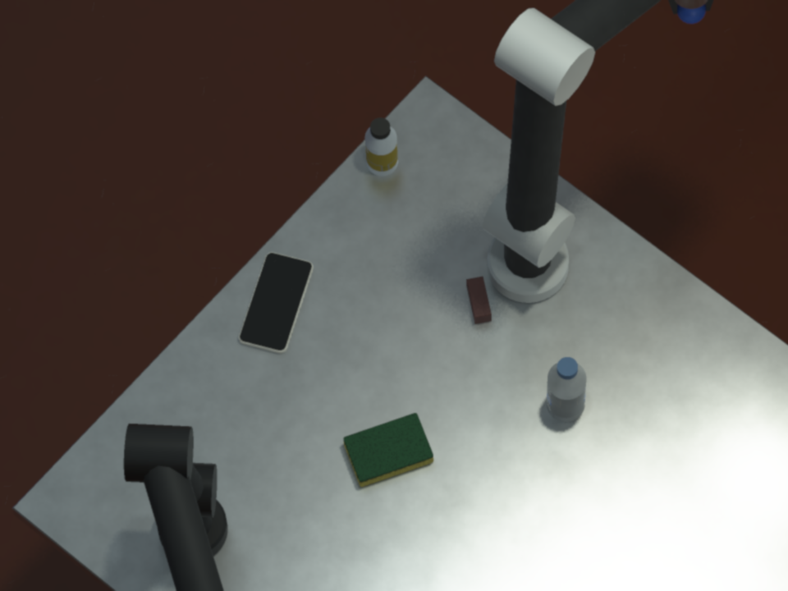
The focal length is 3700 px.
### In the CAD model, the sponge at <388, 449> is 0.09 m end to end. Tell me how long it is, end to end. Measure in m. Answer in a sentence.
It's 0.09 m long.

